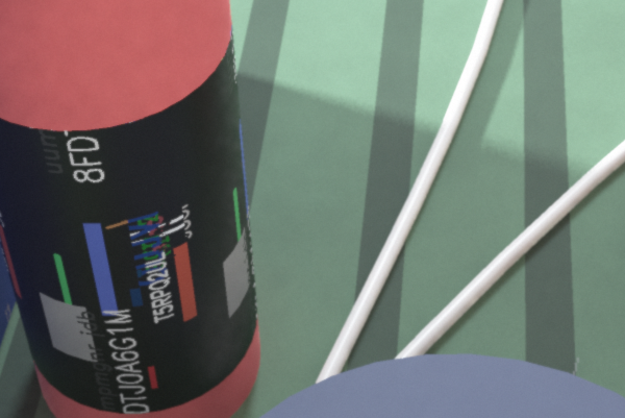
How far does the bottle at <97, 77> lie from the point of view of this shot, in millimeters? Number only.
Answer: 231
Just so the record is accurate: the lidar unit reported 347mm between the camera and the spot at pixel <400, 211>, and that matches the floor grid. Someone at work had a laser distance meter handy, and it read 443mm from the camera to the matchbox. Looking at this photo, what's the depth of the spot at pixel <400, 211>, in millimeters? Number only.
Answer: 347
